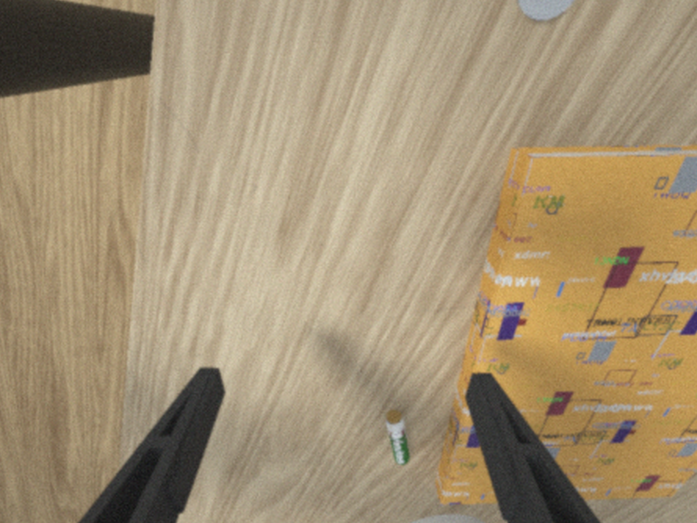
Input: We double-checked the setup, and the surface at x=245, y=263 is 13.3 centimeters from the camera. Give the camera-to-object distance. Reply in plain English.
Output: Based on your figure, 13.3 centimeters.
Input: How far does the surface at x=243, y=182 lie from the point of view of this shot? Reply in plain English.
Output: 11.7 centimeters from the camera.
